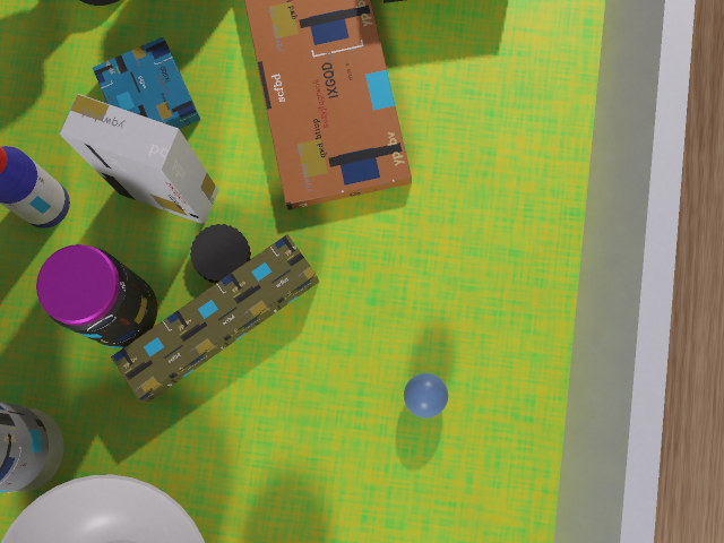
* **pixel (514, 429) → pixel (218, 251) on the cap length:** 31.5 centimeters
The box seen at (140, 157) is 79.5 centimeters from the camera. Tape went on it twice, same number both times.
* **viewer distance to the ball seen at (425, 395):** 88 centimeters
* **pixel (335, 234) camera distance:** 95.4 centimeters
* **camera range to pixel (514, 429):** 90.9 centimeters
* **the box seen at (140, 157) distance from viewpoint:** 79.5 centimeters
